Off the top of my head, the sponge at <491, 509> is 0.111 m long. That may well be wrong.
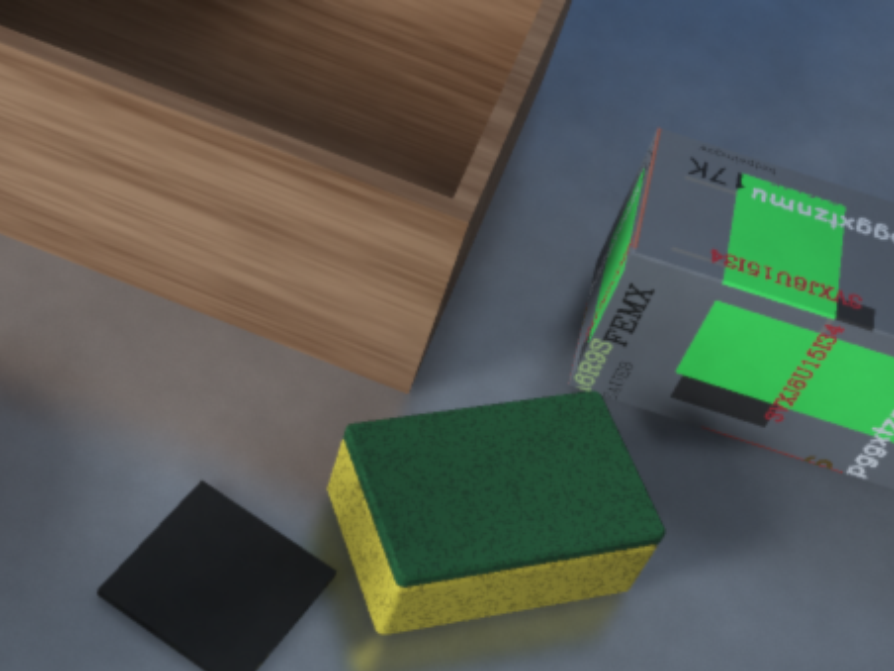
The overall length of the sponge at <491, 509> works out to 0.096 m.
